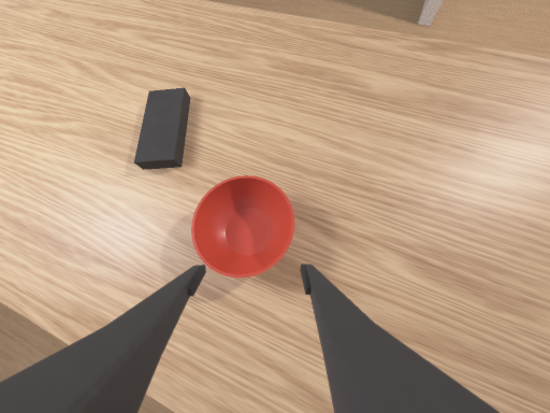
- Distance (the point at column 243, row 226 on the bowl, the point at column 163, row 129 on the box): 18.2 cm
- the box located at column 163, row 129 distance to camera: 30.9 cm
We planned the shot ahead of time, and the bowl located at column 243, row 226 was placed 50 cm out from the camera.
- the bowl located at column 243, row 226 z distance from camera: 50 cm
